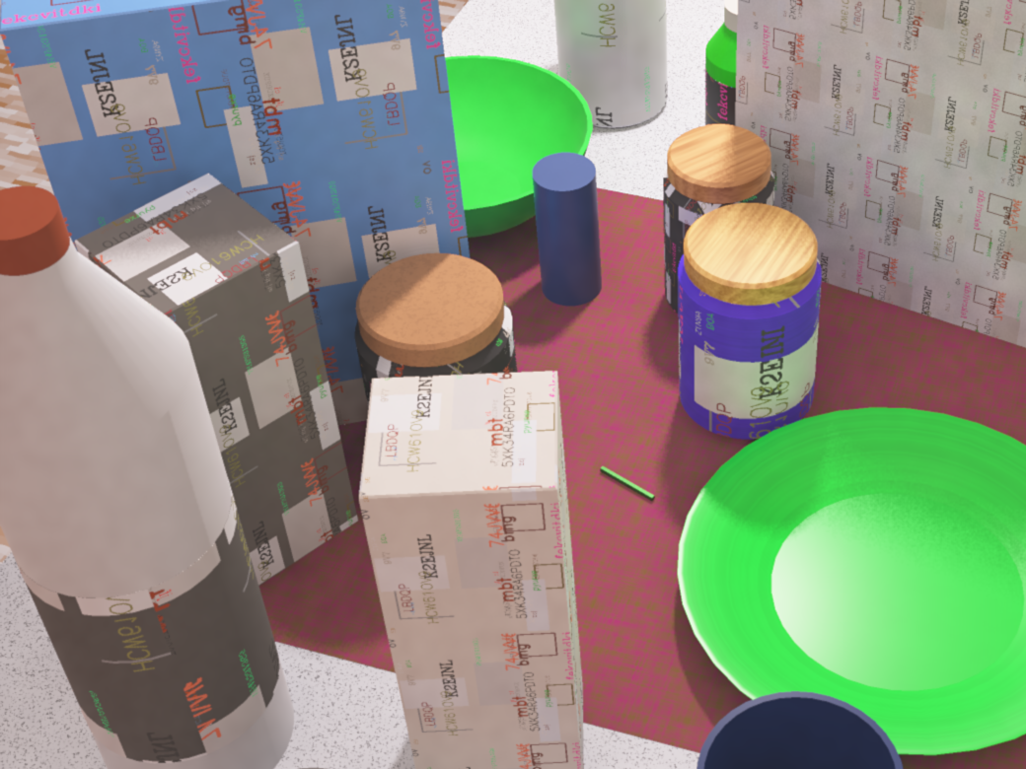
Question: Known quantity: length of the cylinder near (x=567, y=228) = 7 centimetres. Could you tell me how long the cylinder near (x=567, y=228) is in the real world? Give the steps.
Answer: Real size ≈ 7.0 cm (your figure)
No estimate is needed, so the answer is 7.0 cm.
